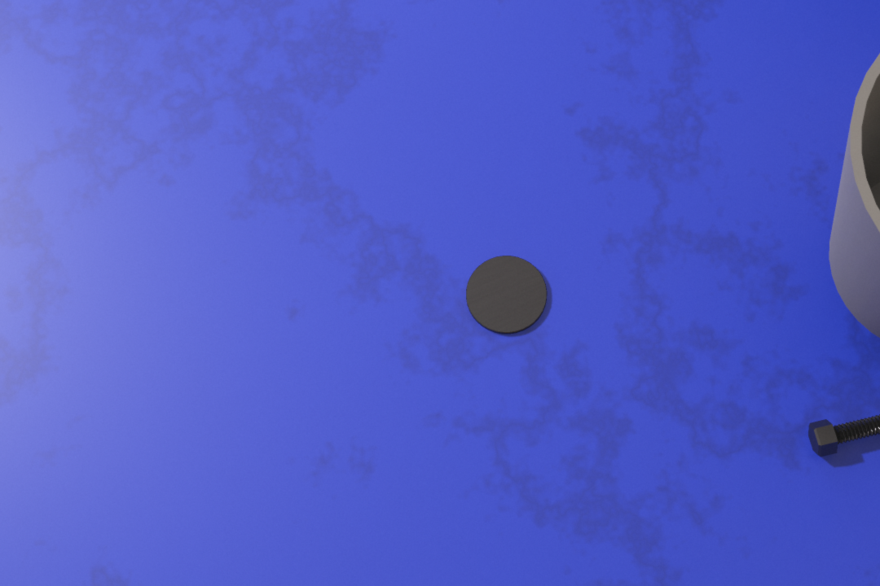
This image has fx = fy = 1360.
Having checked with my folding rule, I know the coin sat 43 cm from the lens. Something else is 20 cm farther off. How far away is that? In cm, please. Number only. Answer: 63
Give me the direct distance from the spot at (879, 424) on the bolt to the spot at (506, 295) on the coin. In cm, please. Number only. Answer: 12.2
